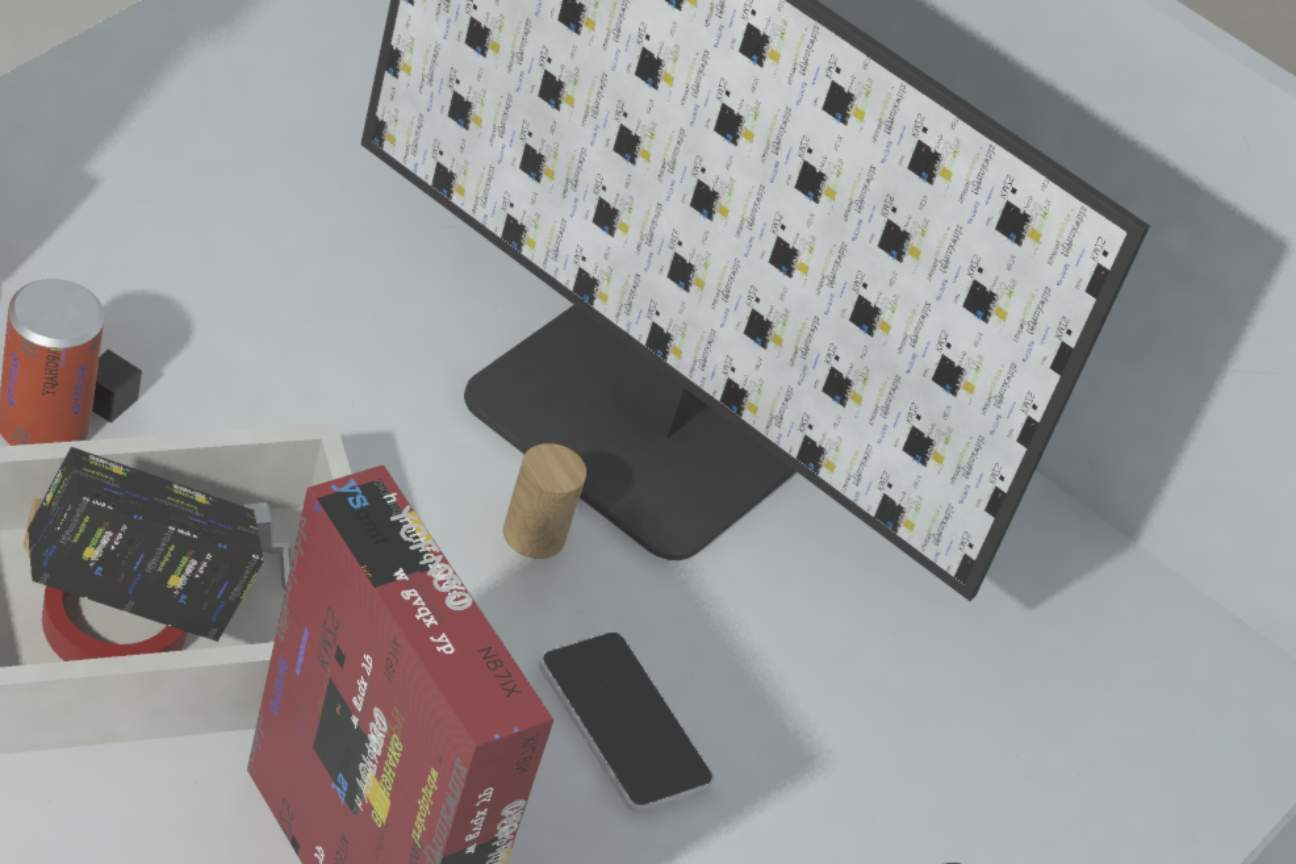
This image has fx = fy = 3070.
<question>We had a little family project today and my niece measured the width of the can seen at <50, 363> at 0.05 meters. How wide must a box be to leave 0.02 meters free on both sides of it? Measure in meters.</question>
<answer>0.09 meters</answer>
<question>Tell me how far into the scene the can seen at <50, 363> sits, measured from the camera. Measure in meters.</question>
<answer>1.62 meters</answer>
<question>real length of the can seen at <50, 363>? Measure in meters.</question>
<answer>0.09 meters</answer>
